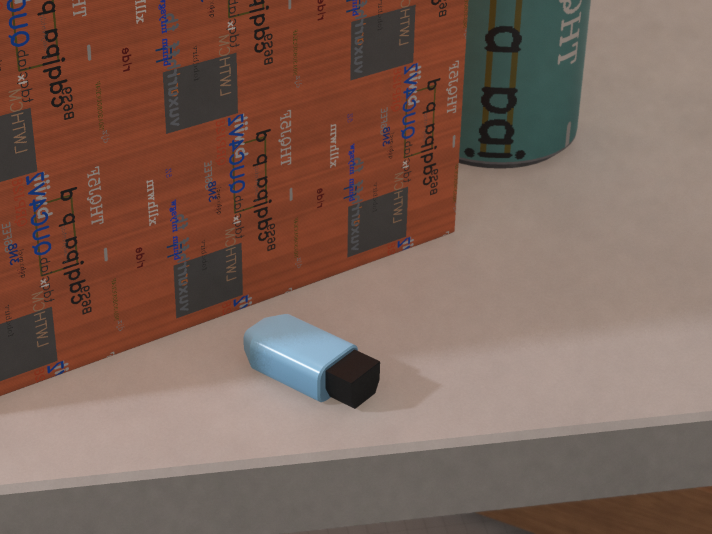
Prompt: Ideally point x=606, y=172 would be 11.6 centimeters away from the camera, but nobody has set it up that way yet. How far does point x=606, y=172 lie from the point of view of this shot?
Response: The camera is separated from point x=606, y=172 by 59.1 centimeters.

